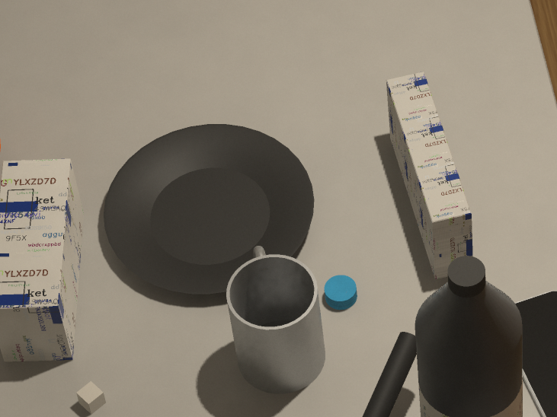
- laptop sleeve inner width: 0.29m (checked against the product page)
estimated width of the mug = 0.08m
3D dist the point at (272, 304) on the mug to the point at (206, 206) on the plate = 0.16m
